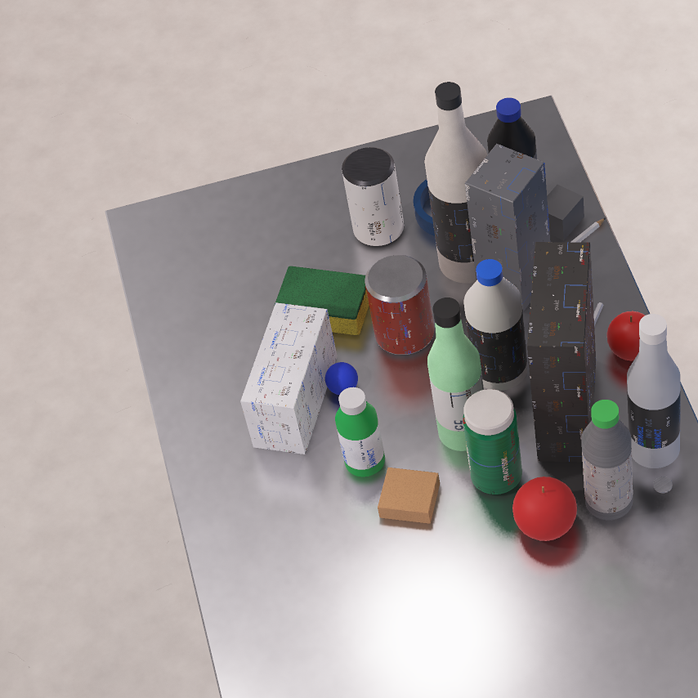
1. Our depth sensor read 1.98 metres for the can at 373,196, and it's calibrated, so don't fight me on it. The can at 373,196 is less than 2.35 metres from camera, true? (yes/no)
Yes
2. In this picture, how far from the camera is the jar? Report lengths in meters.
1.78
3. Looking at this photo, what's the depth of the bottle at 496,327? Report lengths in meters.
1.85
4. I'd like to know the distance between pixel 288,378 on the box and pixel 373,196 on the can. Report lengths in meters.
0.23
